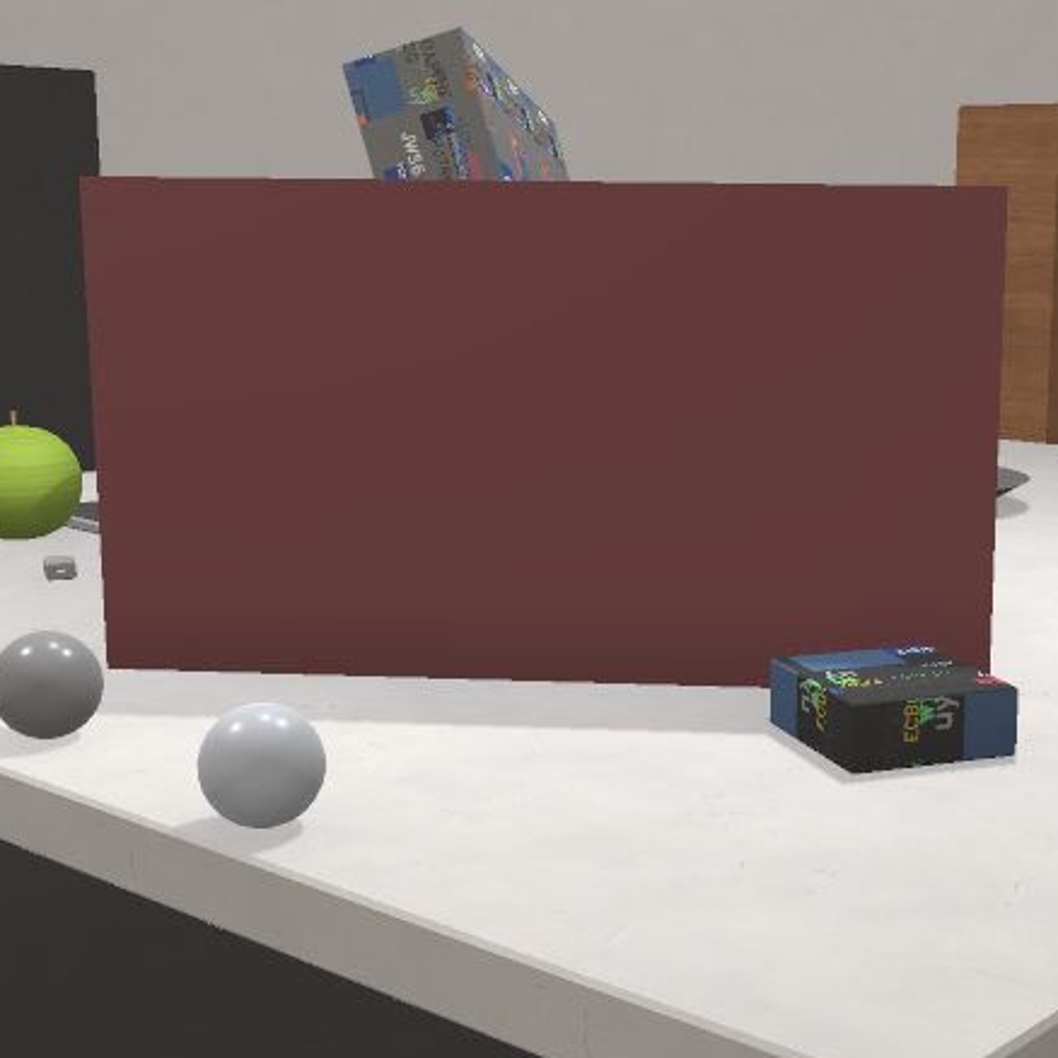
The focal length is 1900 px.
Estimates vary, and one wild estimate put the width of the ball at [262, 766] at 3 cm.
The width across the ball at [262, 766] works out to 4 cm.
